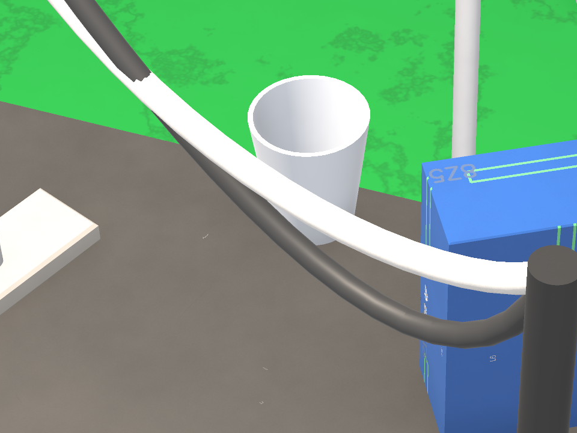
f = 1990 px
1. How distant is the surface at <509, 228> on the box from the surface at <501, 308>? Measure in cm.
5.2
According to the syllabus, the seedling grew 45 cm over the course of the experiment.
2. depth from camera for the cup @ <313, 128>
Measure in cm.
117.8
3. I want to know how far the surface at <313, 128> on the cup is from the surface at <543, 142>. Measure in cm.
127
